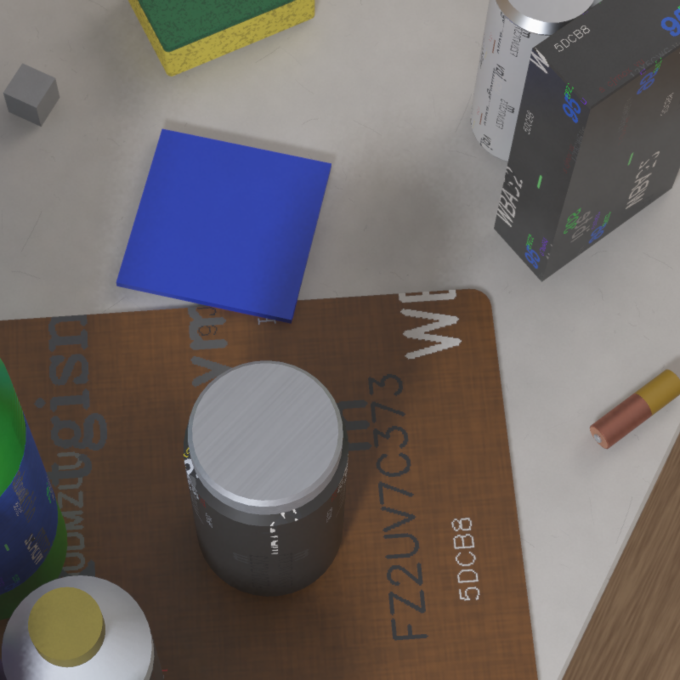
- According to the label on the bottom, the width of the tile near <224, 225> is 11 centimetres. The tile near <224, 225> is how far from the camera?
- 116 centimetres.
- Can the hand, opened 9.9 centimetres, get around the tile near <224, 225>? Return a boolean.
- False
